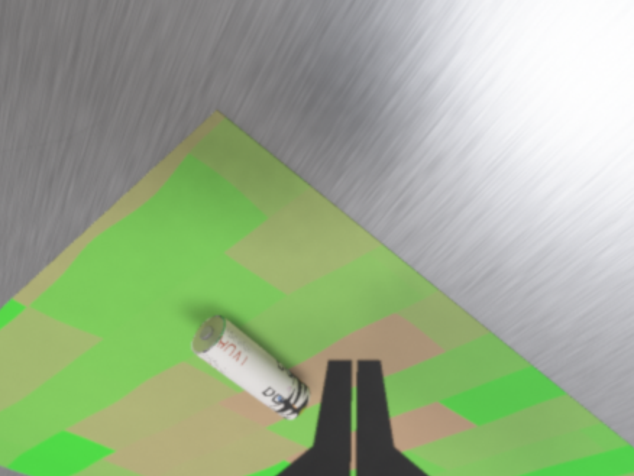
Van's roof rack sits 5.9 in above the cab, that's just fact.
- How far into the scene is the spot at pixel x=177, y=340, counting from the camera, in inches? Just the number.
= 7.8
